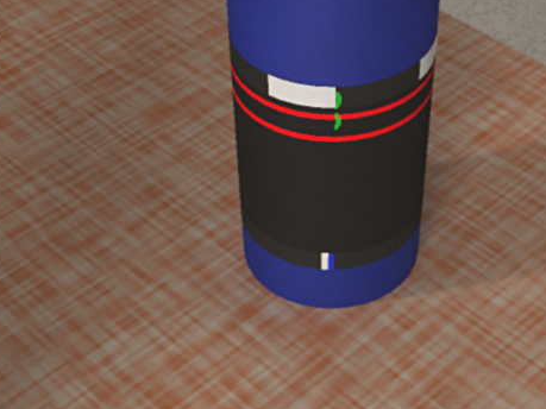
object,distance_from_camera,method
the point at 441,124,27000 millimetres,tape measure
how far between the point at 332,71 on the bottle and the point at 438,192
They're about 95 millimetres apart.

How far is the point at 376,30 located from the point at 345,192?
roughly 45 millimetres

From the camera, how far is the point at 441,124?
I think there's been a mix-up: it looks like 365 millimetres, not 27000 millimetres.

